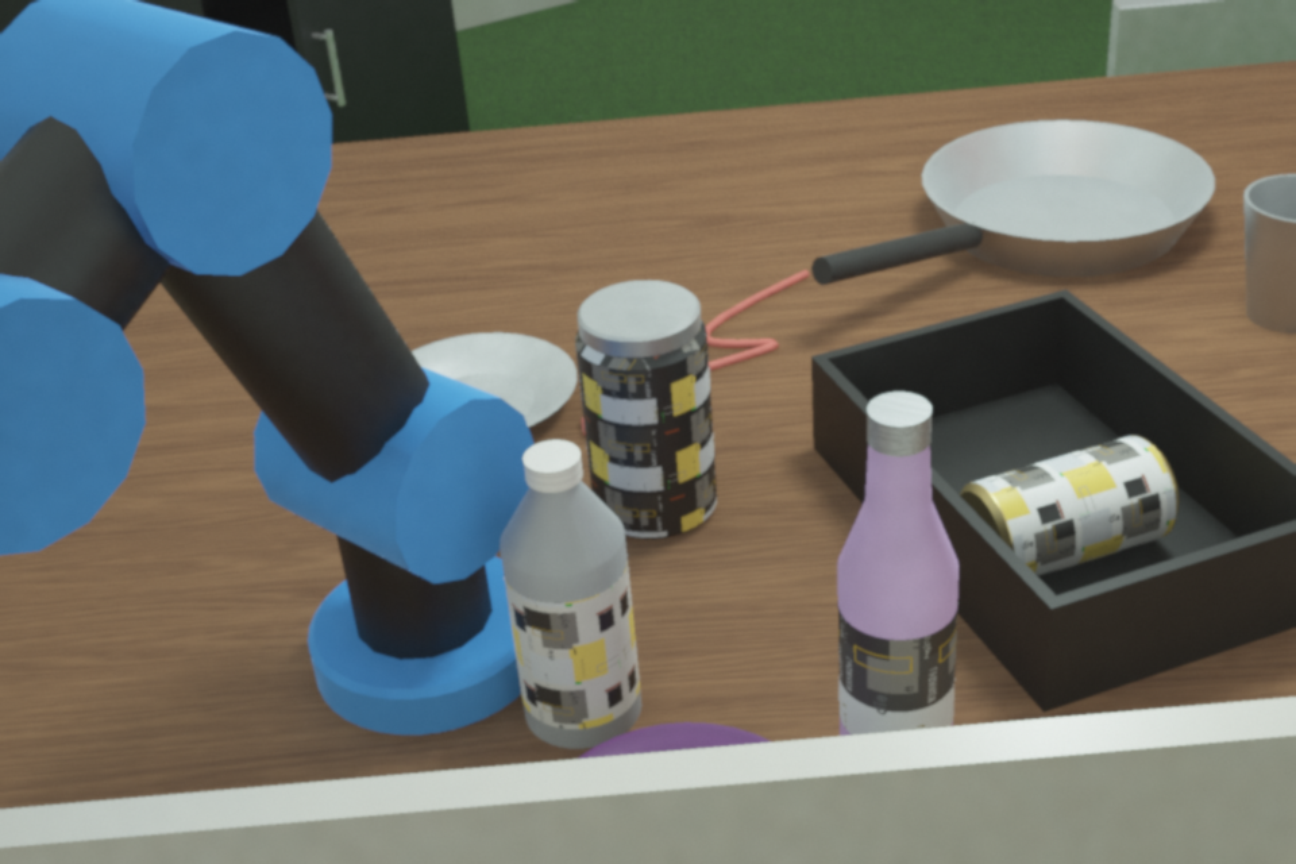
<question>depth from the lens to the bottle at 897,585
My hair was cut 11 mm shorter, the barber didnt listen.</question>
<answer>approximately 812 mm</answer>
